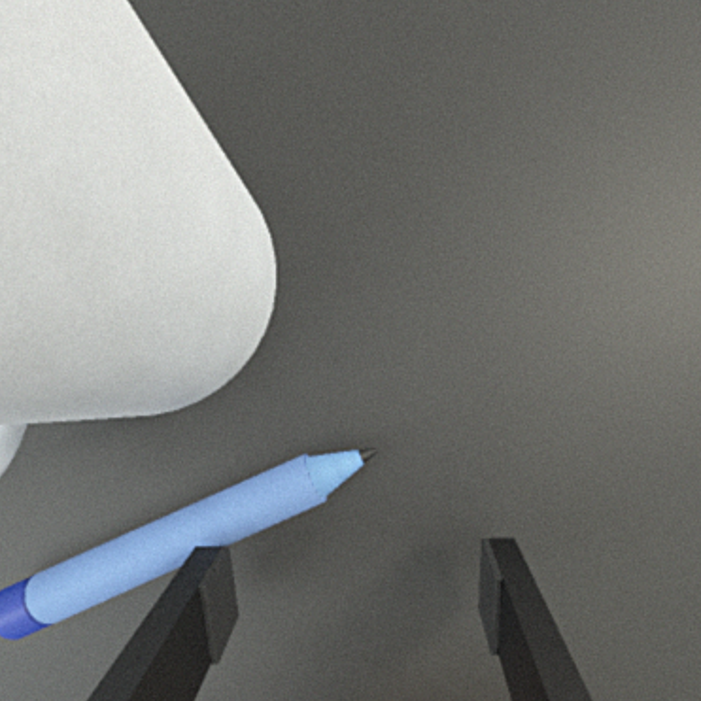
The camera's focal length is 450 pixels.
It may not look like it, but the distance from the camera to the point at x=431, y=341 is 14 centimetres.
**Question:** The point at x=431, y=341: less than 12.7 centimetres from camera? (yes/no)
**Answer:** no

